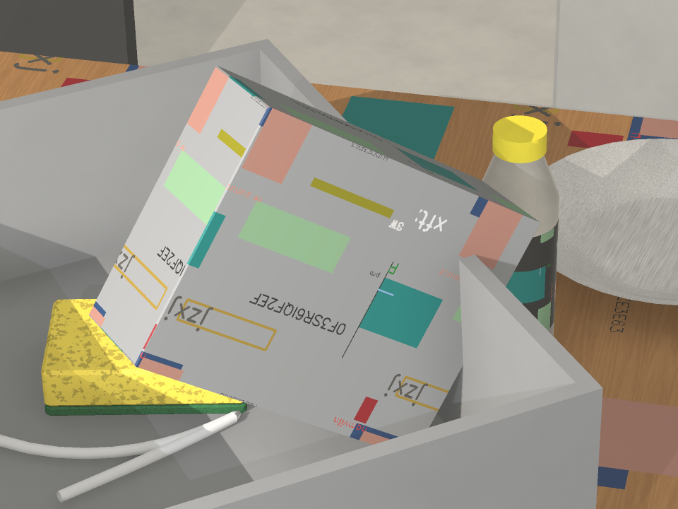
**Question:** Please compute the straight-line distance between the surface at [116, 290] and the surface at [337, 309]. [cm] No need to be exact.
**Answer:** 11 cm

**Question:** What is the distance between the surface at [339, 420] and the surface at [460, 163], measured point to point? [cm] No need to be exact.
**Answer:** 35 cm

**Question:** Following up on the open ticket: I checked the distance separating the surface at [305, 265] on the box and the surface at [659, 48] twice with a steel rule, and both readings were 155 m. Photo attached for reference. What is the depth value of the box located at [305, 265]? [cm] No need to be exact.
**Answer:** 117 cm

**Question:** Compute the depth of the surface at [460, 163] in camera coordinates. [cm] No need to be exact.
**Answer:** 152 cm

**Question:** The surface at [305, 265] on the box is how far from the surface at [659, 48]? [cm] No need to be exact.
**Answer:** Roughly 155 cm. The 155 m figure must have the wrong number or unit.

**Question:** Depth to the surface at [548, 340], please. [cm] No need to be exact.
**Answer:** 115 cm

